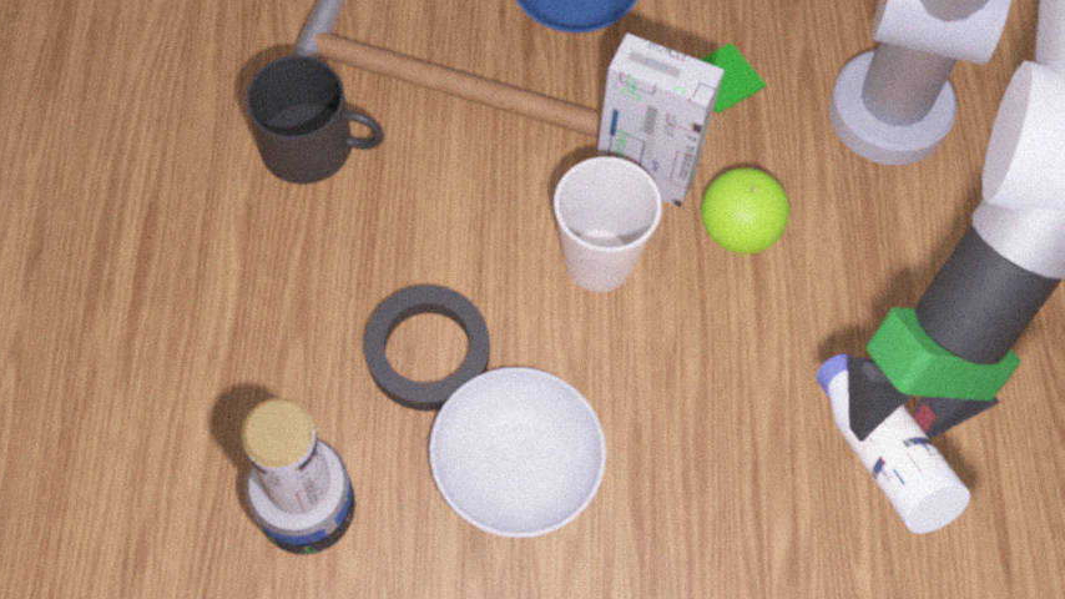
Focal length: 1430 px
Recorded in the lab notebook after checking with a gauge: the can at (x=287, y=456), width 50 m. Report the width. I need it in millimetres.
I think there's been a mix-up: it looks like 50 millimetres, not 50 m.

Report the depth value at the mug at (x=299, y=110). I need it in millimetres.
~1405 millimetres

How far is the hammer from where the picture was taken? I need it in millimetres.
~1394 millimetres

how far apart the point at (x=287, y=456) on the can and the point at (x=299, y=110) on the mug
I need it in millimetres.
~461 millimetres

